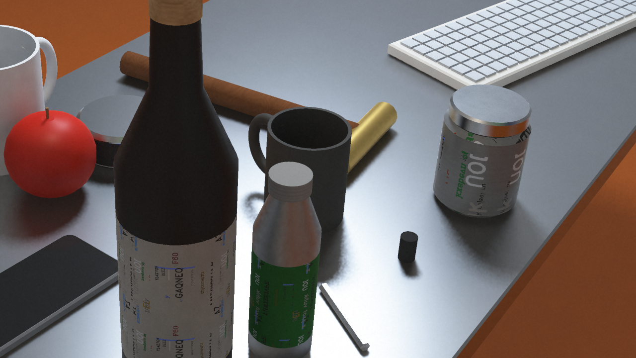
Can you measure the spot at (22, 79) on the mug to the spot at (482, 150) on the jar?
40cm
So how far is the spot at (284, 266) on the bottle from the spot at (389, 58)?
51.9cm
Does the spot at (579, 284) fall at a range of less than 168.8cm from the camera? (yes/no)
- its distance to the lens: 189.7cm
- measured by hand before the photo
No
